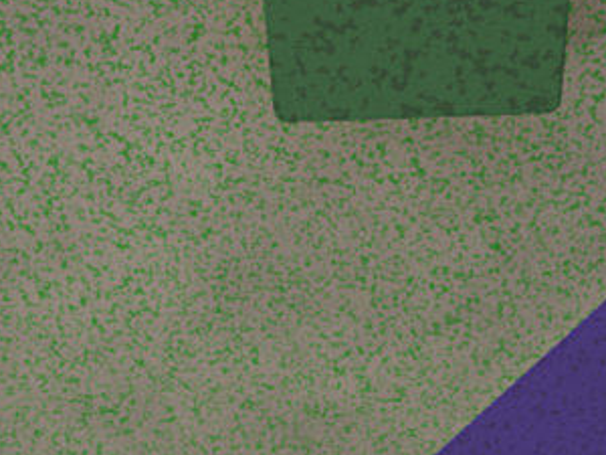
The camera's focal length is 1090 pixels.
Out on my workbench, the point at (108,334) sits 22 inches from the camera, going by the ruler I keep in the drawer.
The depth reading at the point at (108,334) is 22 inches.
